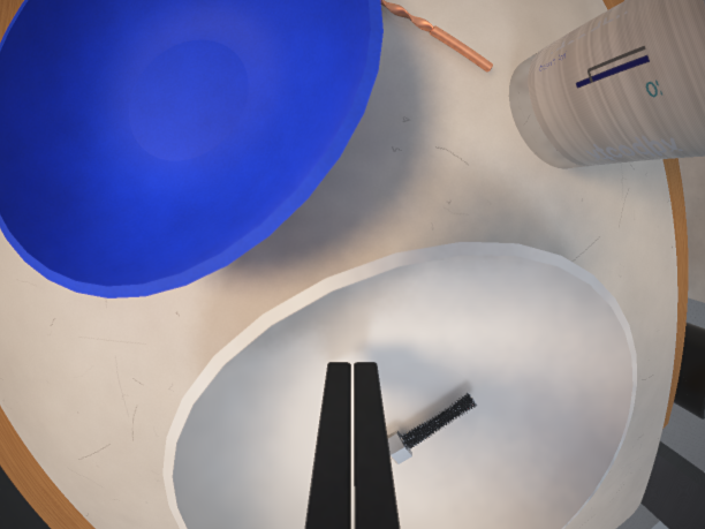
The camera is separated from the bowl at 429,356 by 0.127 metres.
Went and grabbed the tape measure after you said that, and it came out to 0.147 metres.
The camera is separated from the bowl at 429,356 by 0.147 metres.
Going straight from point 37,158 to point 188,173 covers 0.069 metres.
